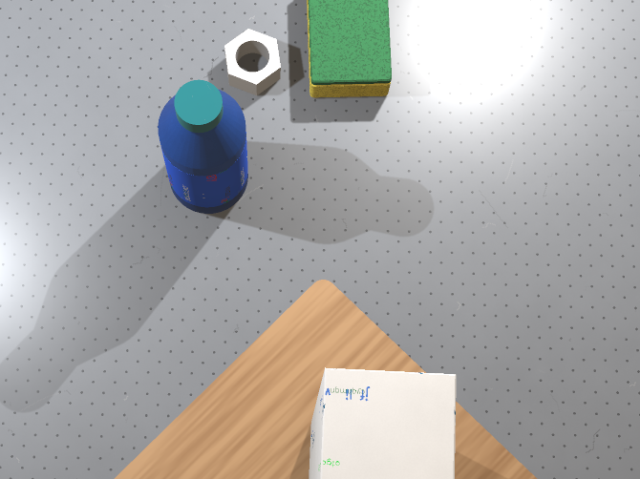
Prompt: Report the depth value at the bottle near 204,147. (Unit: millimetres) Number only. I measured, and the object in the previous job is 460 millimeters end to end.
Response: 764

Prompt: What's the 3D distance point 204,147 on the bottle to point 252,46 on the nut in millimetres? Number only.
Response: 154

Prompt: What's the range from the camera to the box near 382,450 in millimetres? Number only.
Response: 625

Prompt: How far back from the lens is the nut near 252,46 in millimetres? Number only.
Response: 883

